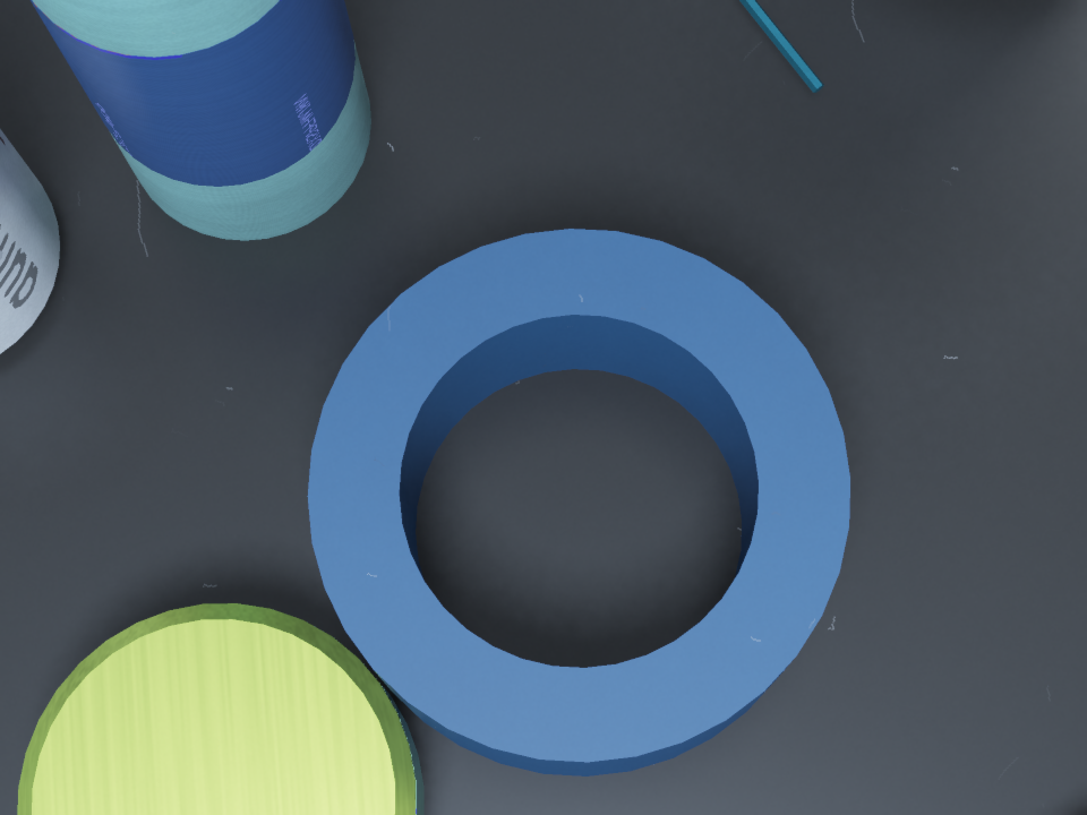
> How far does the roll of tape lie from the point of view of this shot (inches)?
18.7
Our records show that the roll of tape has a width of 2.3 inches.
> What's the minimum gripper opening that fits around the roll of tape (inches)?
2.3
